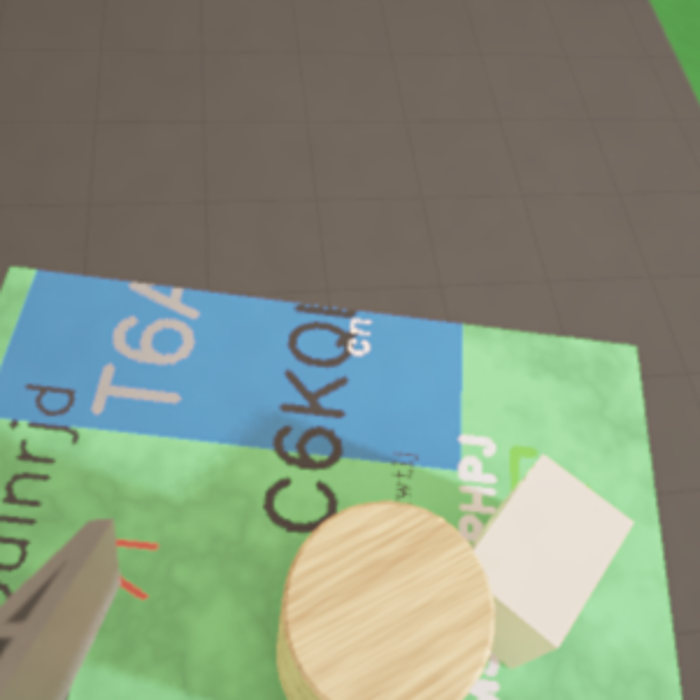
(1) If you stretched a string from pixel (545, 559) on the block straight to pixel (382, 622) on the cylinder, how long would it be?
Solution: 2.4 inches.
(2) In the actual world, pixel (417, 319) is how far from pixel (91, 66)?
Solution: 7.8 inches.
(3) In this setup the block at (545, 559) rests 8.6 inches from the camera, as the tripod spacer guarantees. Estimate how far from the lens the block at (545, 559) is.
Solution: 8.6 inches.
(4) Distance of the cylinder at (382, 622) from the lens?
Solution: 7.1 inches.
